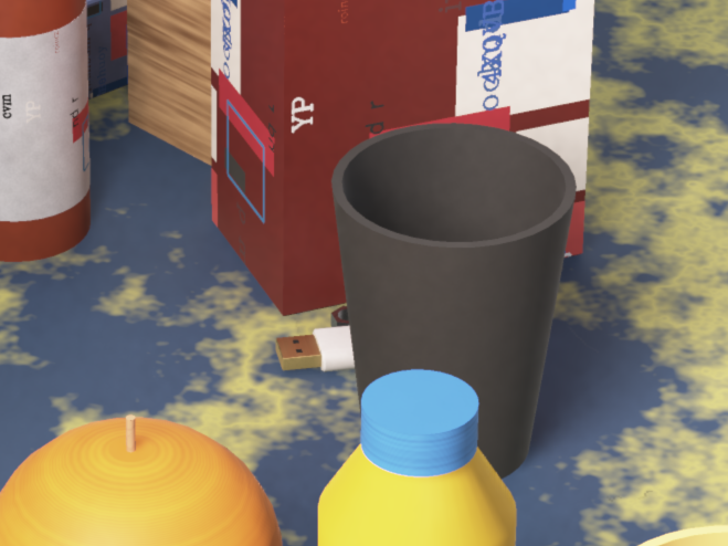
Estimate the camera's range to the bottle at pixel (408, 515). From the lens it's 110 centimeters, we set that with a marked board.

110 centimeters

